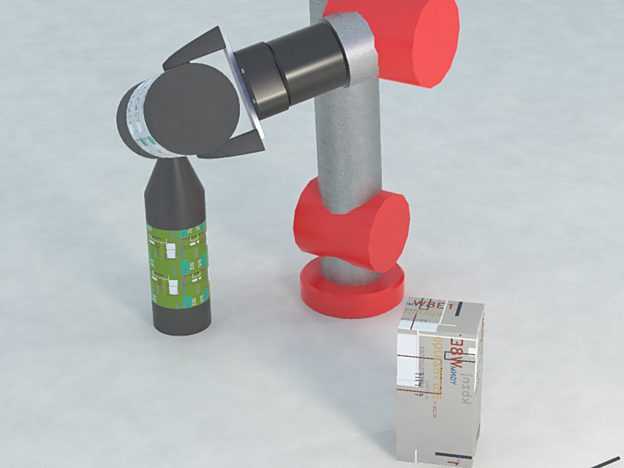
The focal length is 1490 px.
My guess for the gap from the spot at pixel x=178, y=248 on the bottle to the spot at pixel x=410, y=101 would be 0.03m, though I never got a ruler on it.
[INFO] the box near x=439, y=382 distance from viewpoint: 1.59m
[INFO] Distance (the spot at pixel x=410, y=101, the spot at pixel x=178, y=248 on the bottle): 0.92m
